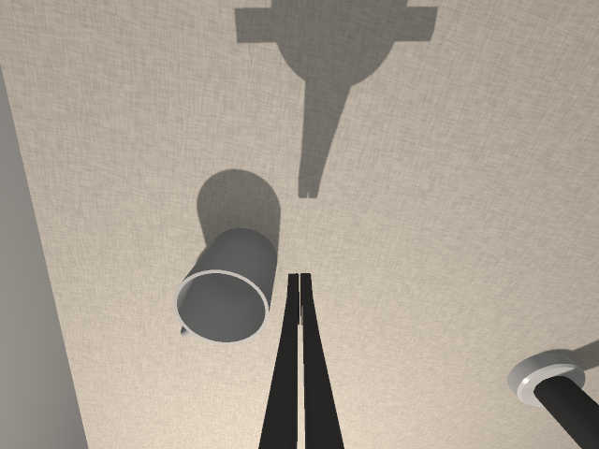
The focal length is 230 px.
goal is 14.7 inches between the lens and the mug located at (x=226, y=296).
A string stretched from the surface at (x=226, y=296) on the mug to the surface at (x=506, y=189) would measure 12.5 inches.
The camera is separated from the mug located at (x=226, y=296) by 10.1 inches.
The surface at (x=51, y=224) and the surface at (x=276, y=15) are 12.1 inches apart.
